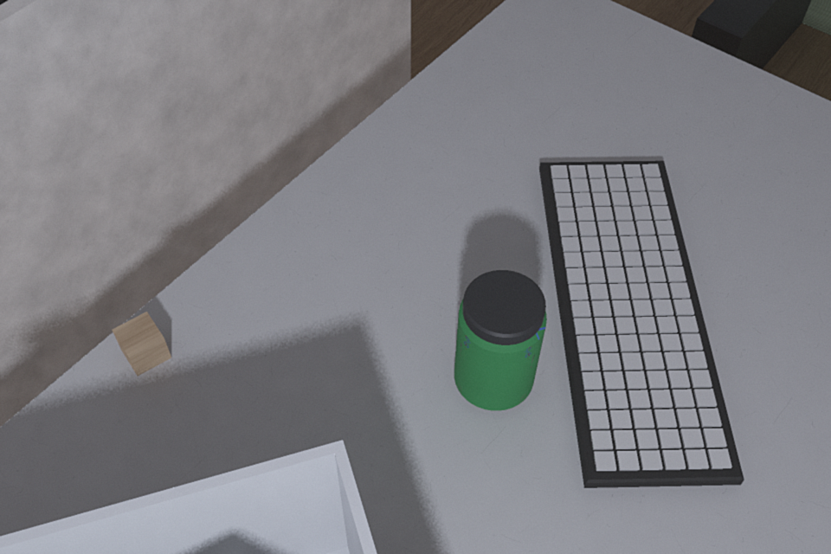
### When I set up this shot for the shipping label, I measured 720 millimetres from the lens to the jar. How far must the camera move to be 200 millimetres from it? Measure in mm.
520 millimetres.

